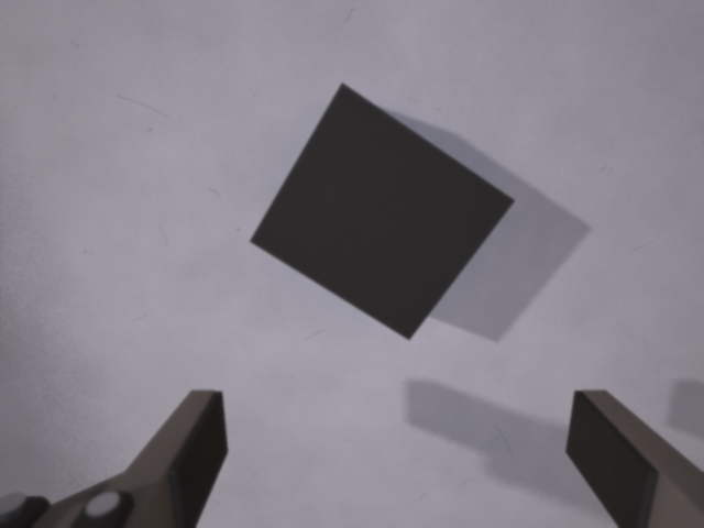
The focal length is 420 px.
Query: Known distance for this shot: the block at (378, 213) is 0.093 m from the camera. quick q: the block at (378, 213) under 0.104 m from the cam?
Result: Yes
